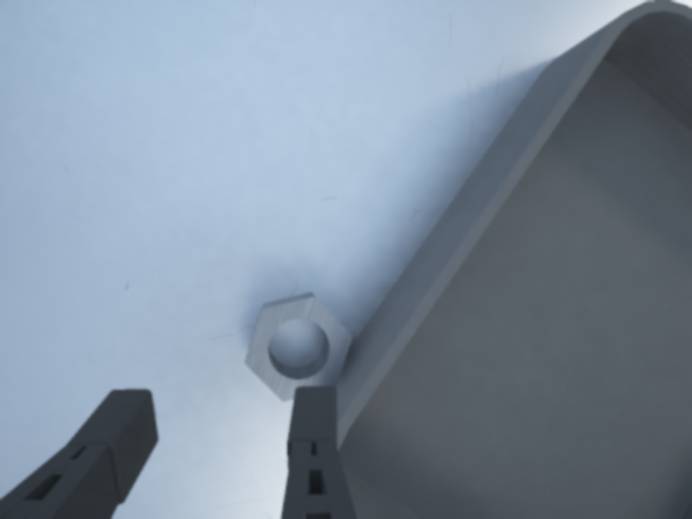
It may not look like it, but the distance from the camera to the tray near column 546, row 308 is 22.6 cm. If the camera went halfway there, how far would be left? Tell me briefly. That comes to 11.3 cm.
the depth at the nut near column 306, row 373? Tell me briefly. Depth: 19.8 cm.
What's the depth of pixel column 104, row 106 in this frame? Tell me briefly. 19.6 cm.
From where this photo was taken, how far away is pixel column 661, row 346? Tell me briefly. The camera is 23.6 cm from pixel column 661, row 346.
